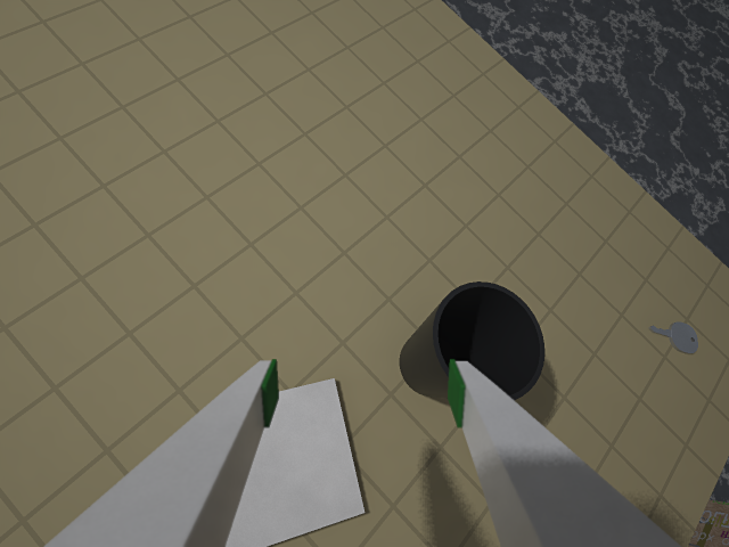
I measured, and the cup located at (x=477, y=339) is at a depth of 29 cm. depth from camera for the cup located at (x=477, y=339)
29 cm
